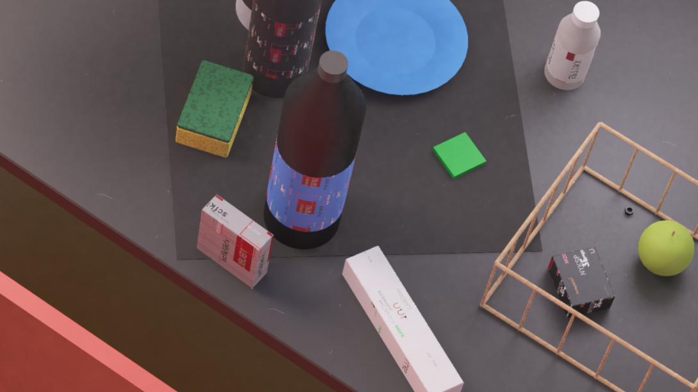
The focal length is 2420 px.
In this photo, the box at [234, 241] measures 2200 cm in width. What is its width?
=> That 2200 cm doesn't fit this picture. I'd estimate 9 cm.
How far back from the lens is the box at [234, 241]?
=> About 265 cm.
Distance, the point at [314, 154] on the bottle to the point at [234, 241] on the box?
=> About 15 cm.
